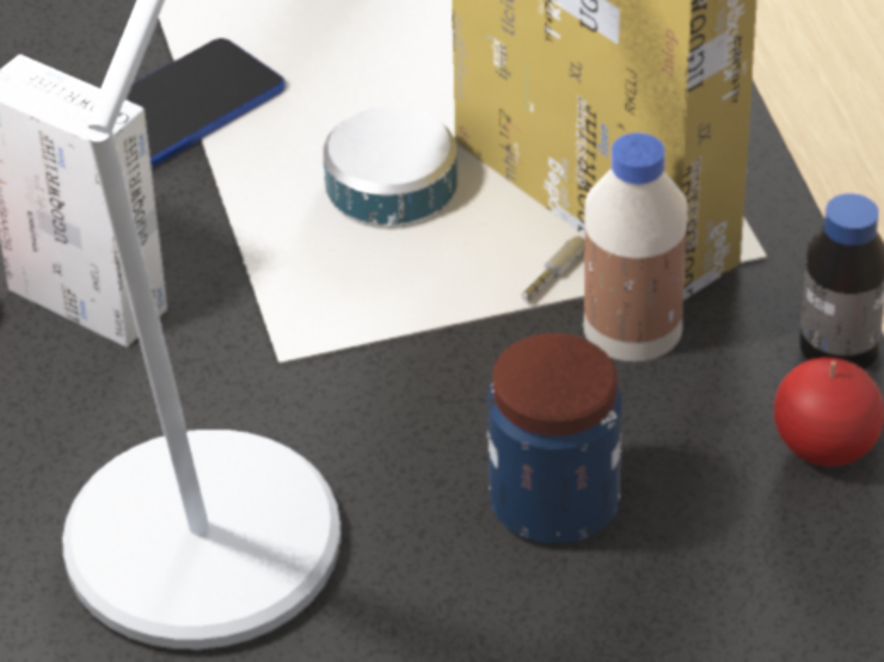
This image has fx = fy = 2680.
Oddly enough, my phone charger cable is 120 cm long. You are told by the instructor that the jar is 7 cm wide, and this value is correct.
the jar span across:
7 cm
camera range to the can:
167 cm
